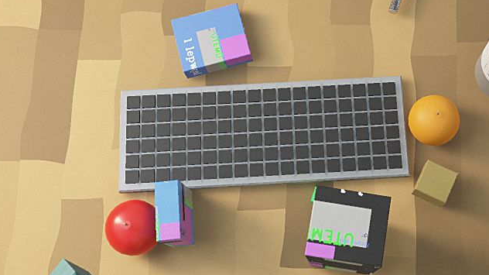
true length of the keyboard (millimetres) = 356
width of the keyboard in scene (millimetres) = 129
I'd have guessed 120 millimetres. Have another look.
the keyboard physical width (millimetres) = 129
